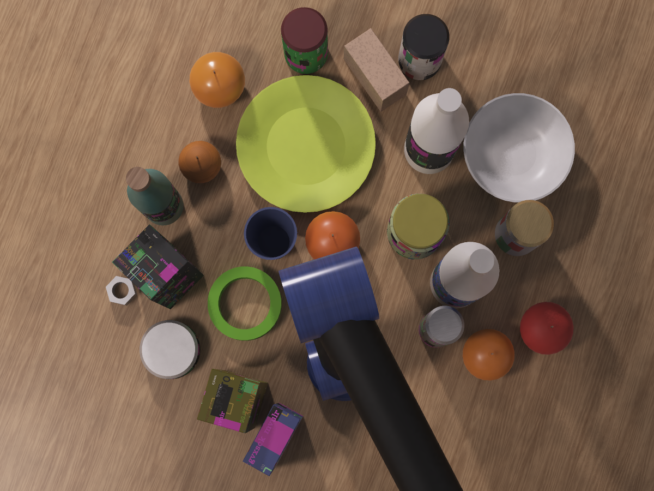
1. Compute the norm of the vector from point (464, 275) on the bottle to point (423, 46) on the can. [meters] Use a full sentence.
Measured in 3D, the distance from point (464, 275) on the bottle to point (423, 46) on the can is 0.35 meters.
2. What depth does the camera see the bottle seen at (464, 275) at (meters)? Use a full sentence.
The distance between the lens and the bottle seen at (464, 275) is 1.47 meters.
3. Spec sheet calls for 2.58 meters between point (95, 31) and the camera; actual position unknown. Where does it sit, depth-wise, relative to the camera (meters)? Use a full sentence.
Measured from the camera, point (95, 31) is 1.75 meters away.
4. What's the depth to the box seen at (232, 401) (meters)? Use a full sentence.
Measured from the camera, the box seen at (232, 401) is 1.5 meters away.
